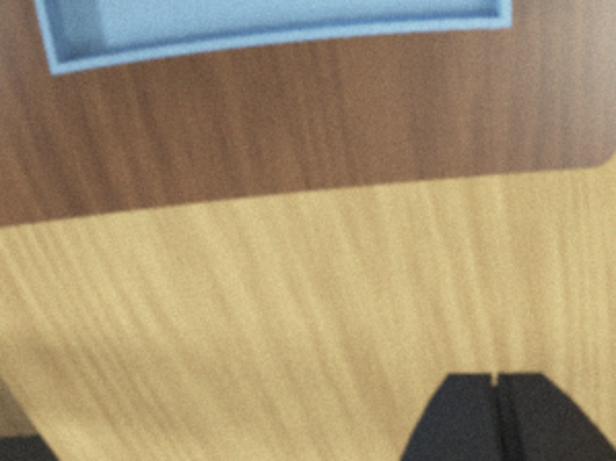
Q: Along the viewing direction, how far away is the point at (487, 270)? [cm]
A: 29.8 centimeters
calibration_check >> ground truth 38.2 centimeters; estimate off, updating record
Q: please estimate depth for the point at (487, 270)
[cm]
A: 38.2 centimeters
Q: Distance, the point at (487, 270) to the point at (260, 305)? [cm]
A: 13.8 centimeters
